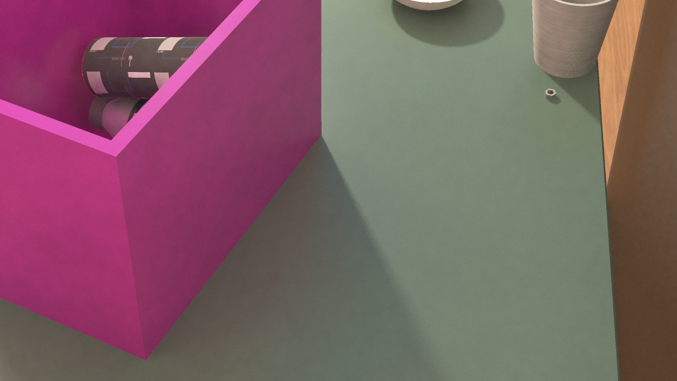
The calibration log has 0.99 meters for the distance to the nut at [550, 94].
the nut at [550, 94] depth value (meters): 0.99
